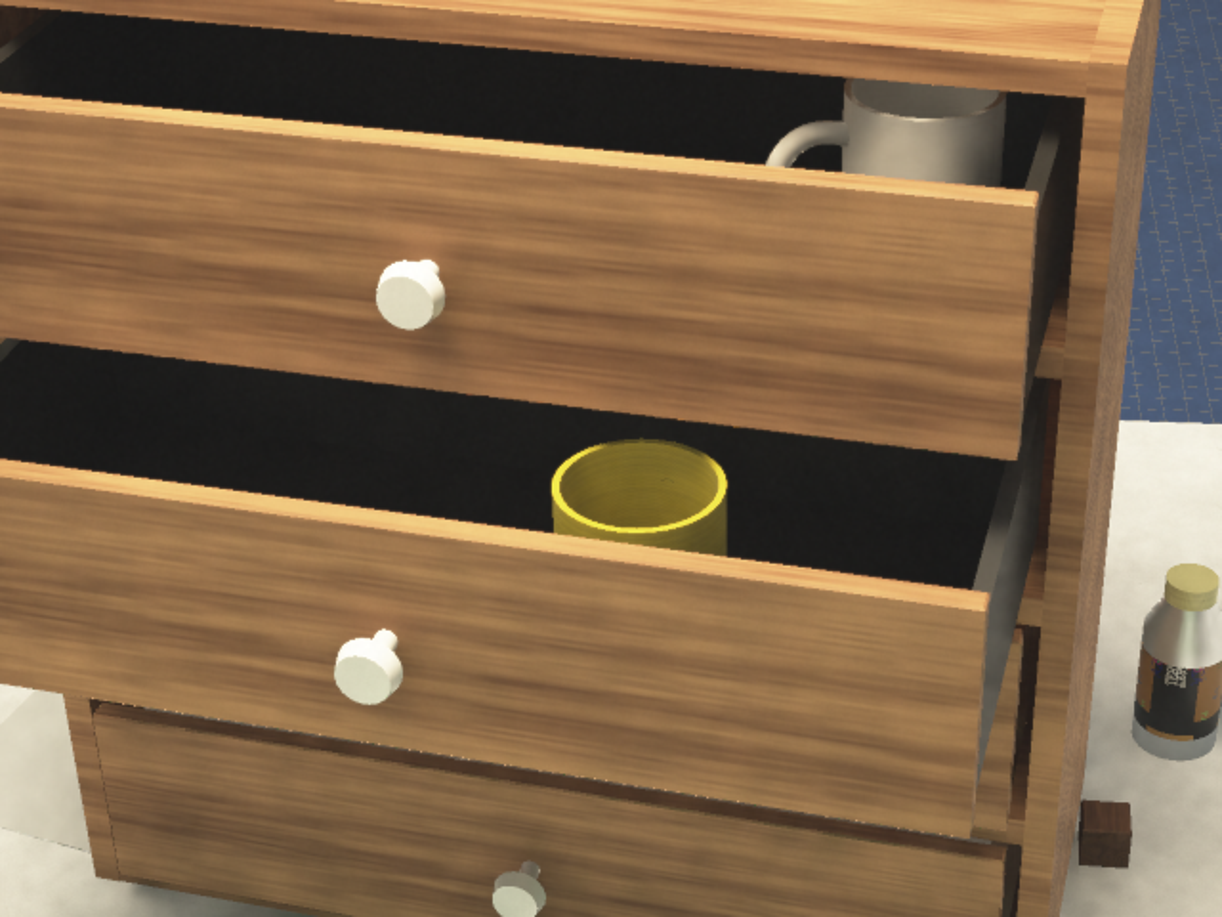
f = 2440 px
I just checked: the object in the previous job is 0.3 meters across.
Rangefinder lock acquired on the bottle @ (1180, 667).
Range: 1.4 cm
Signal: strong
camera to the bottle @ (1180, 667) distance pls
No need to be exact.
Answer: That 1.4 cm doesn't fit this picture. I'd estimate 1.4 meters.
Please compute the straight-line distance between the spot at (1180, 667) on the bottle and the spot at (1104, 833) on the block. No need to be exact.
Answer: Approx. 0.1 meters
